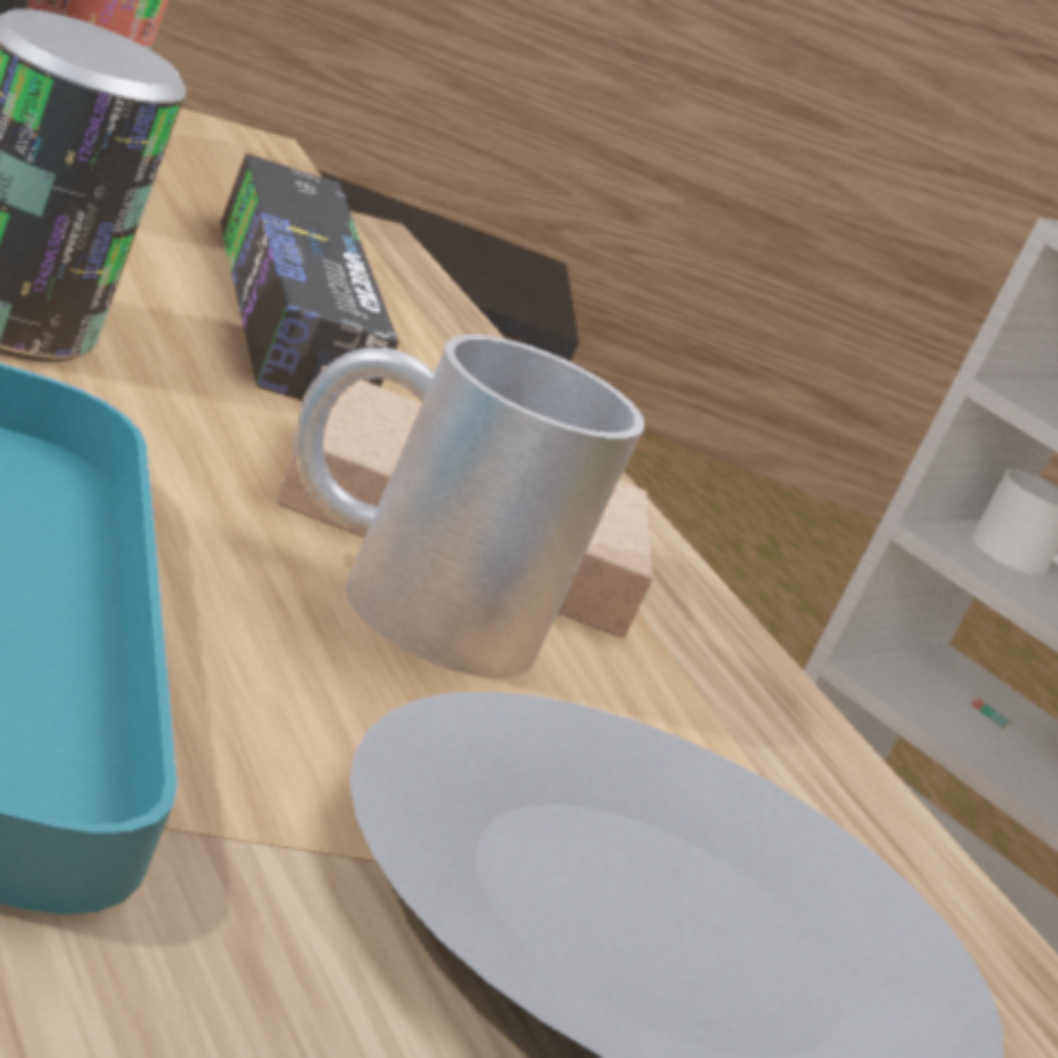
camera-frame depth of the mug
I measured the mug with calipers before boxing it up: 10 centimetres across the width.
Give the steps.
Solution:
Physical span ≈ 10.0 cm (as stated)
Opposite edges: (297, 418), (585, 552)
Span in pixels = √((585 - 297)² + (552 - 418)²) = 318 px
Focal length ≈ 2330 px
Depth = focal length · physical span / span in pixels = 2330 · 10.0 / 318 = 73.3 cm
